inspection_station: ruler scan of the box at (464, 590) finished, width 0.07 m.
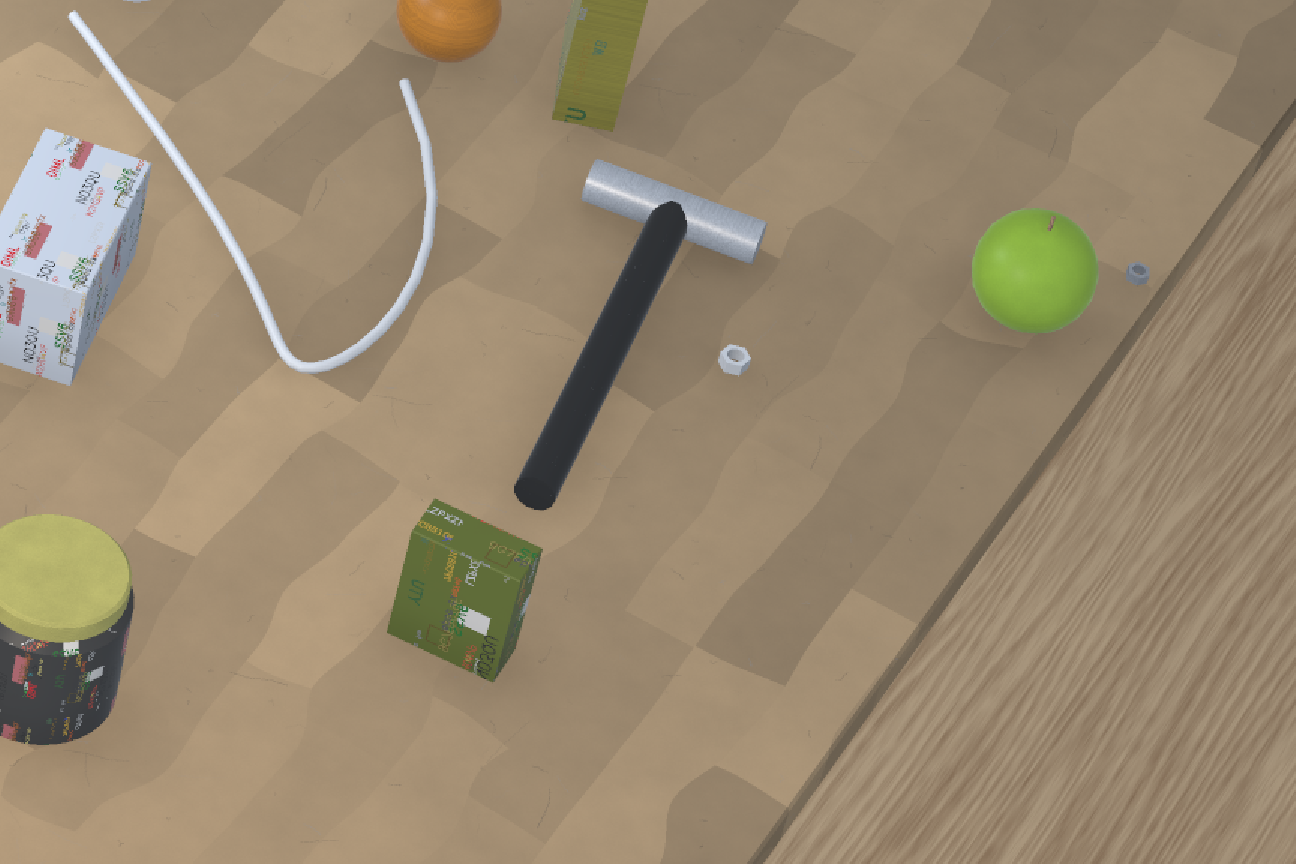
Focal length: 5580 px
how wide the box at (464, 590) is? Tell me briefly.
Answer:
0.07 m
